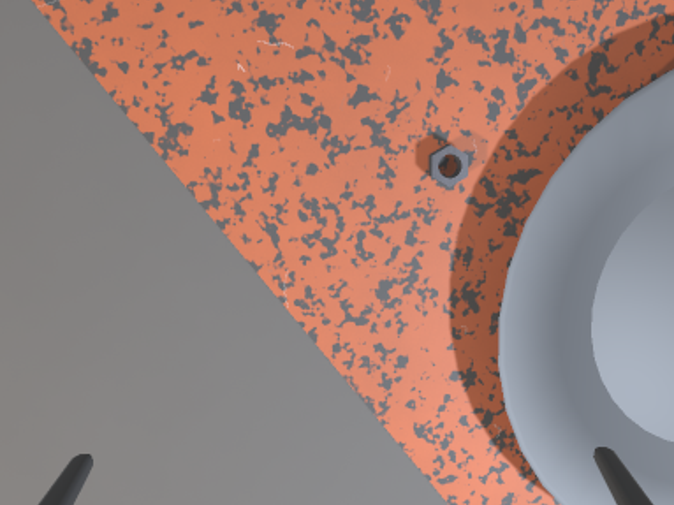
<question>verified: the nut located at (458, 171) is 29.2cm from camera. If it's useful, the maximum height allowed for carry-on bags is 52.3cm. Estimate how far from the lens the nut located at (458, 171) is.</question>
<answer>29.2cm.</answer>
